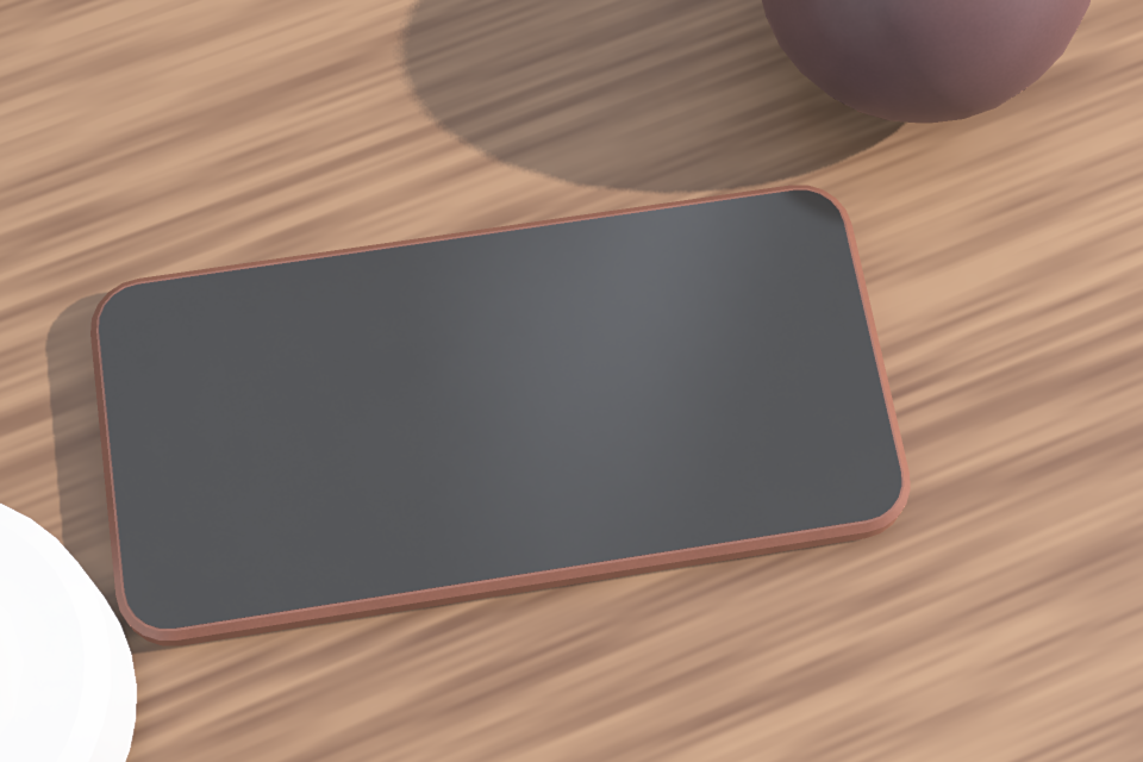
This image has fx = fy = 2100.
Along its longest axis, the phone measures 15.9 centimeters.
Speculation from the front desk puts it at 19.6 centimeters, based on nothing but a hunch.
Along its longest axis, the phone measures 15.9 centimeters.
